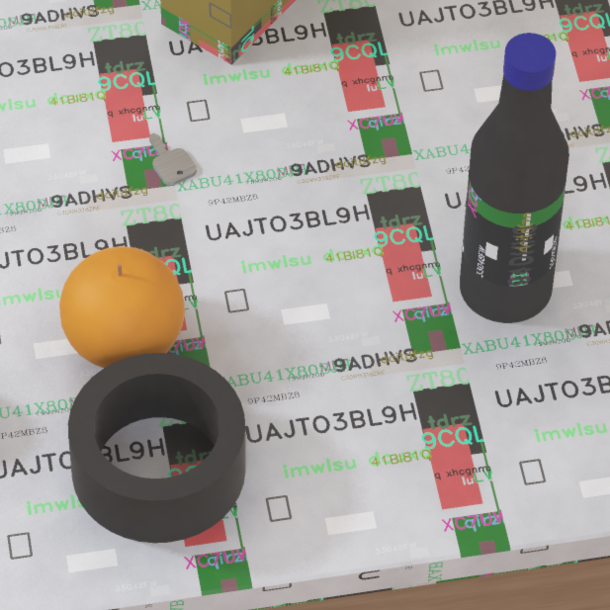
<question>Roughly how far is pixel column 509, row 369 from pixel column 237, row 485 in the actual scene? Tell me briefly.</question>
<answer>Looks like 0.2 m.</answer>
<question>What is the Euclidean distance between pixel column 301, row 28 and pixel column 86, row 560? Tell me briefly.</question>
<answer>It comes to 0.44 m.</answer>
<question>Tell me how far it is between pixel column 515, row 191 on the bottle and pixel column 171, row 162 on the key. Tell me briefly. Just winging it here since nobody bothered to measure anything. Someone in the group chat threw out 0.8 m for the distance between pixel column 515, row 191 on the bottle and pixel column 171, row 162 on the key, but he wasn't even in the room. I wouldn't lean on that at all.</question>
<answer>Close to 0.28 m.</answer>
